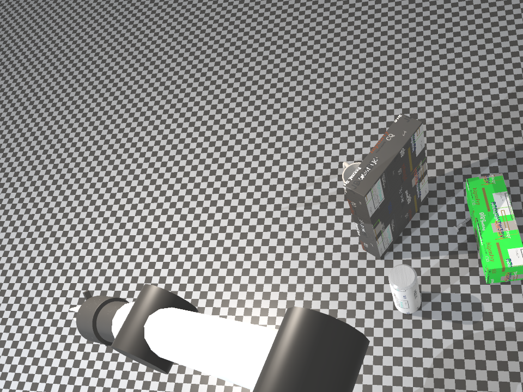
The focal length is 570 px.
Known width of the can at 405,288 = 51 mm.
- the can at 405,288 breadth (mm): 51
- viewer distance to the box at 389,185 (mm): 1087
